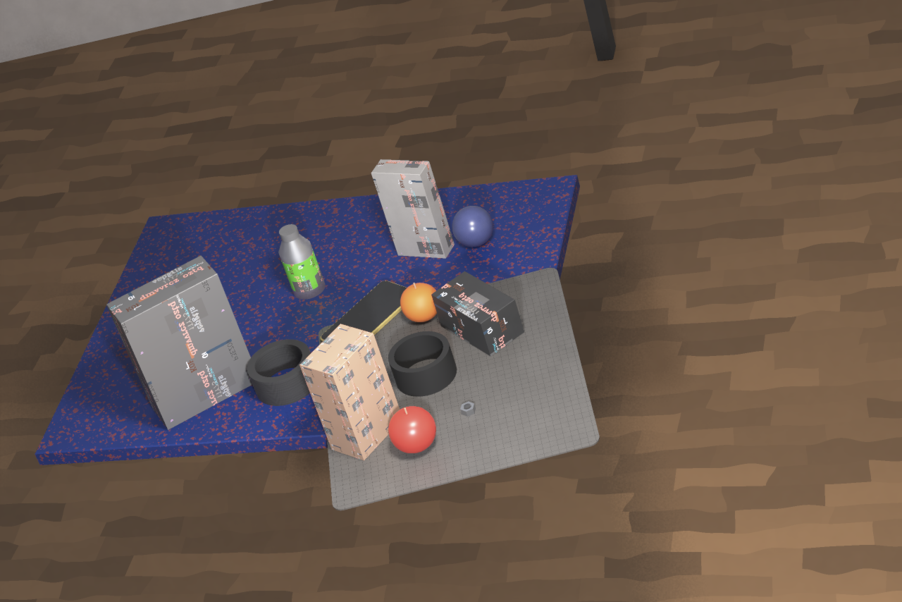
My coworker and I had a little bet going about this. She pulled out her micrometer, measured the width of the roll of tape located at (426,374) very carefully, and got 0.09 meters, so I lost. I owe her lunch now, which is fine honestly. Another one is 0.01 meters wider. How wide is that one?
0.1 meters
